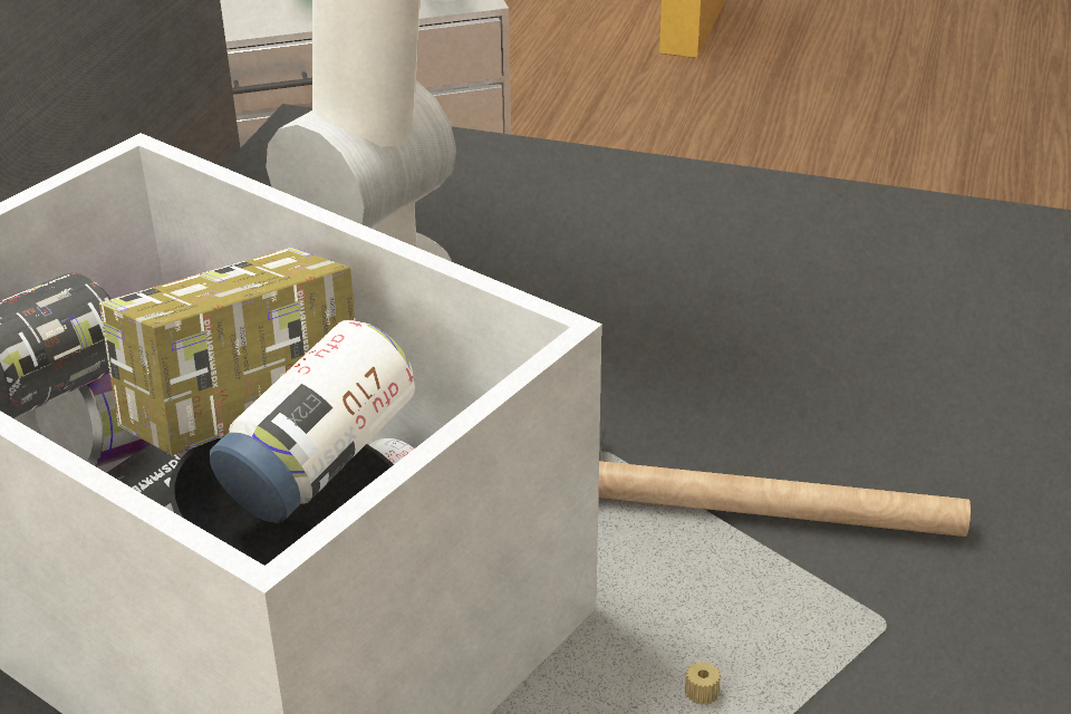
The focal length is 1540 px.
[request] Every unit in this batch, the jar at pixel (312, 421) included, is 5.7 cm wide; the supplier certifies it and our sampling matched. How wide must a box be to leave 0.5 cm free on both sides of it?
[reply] Going by the figure you gave, it's 6.7 cm.
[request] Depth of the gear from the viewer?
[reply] That's 87.8 cm.
